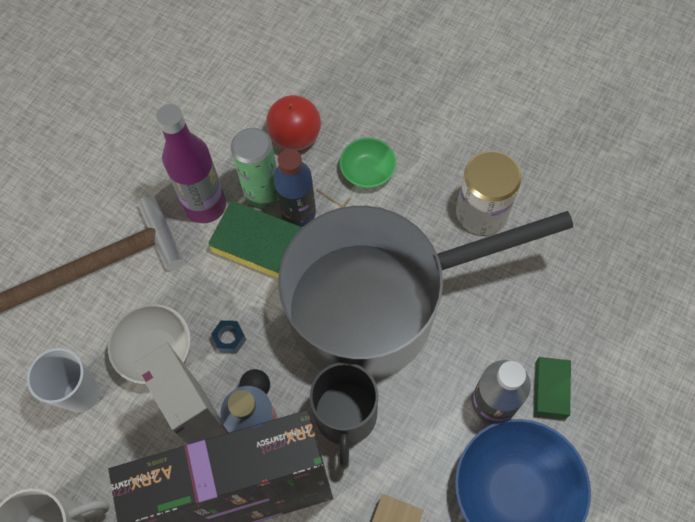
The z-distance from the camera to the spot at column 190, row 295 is 110.3 centimetres.
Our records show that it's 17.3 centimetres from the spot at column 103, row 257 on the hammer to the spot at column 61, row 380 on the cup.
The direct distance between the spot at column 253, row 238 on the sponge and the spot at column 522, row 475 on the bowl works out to 46.5 centimetres.
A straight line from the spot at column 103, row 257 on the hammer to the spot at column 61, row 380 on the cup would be 17.3 centimetres long.
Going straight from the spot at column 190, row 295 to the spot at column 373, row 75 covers 43.5 centimetres.
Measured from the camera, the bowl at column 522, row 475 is 99.6 centimetres away.
